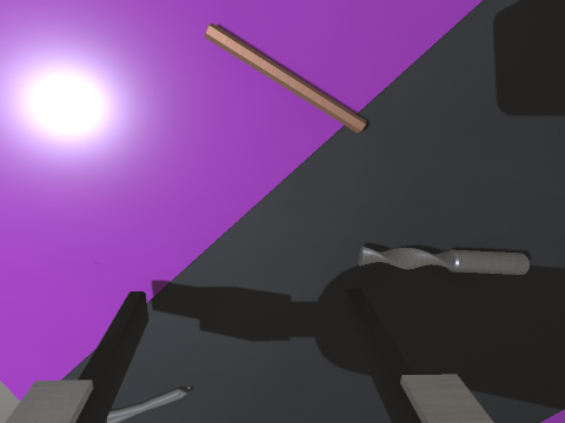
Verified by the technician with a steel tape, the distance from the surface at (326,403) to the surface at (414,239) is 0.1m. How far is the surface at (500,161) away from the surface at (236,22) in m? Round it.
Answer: 0.12m.
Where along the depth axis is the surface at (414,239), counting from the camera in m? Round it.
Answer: 0.16m.
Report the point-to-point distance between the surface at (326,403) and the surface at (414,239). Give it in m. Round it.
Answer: 0.1m.
